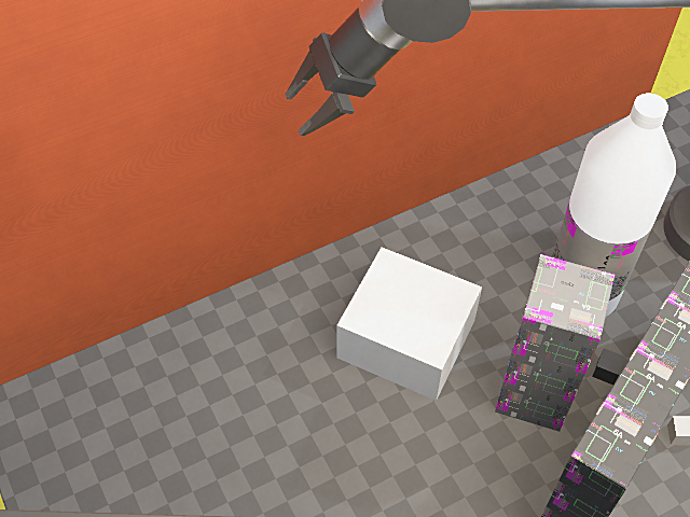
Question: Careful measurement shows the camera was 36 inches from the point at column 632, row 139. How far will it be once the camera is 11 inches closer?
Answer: 25 inches

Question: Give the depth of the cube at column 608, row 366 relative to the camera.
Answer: 42 inches

